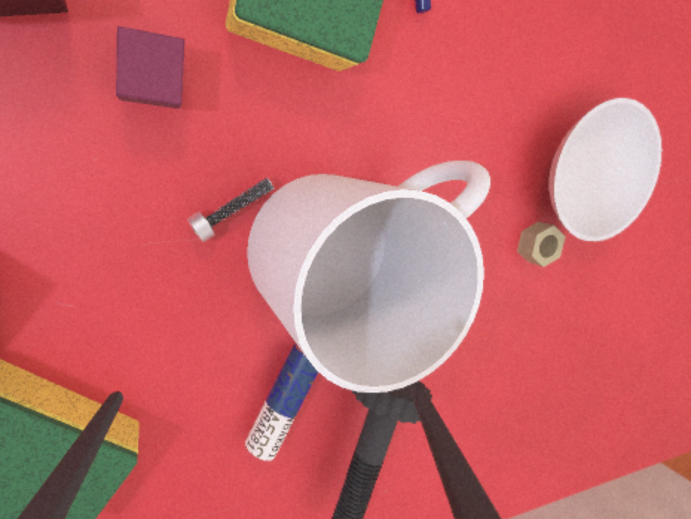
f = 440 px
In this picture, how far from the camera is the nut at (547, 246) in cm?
about 32.9 cm
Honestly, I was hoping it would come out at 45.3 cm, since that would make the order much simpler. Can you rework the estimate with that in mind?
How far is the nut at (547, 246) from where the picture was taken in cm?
about 32.9 cm
